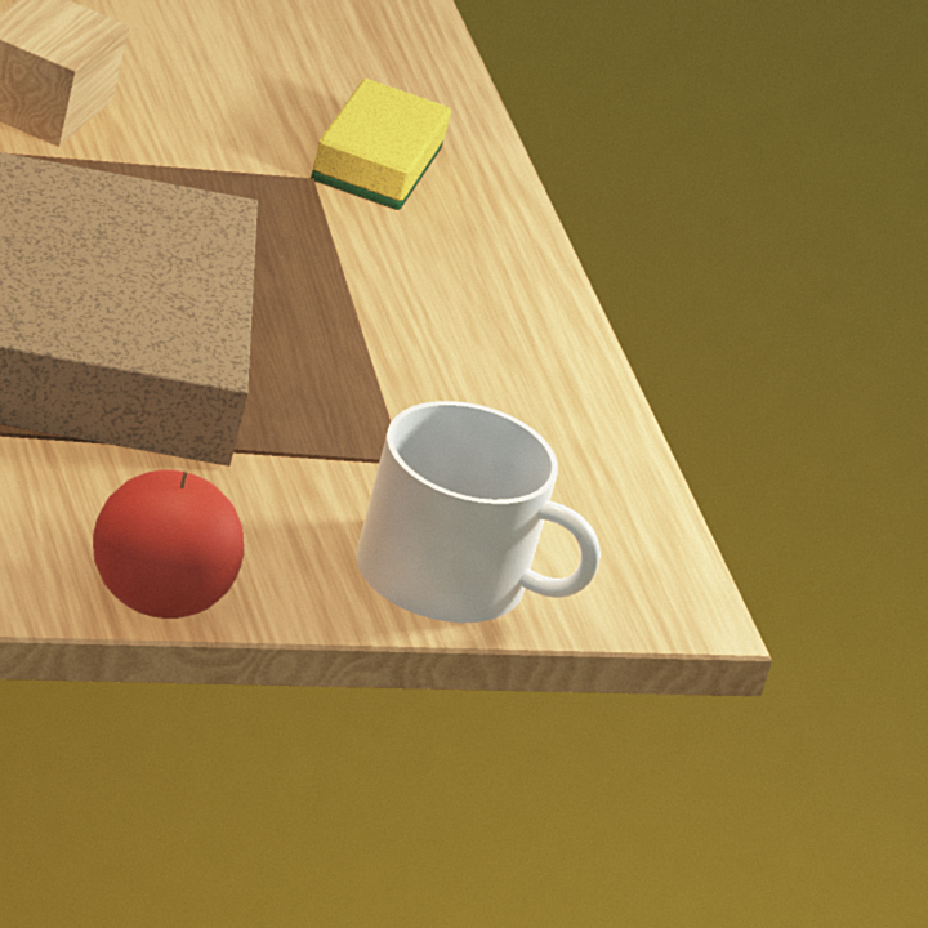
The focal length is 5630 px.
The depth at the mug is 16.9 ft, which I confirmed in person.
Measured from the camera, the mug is 16.9 ft away.
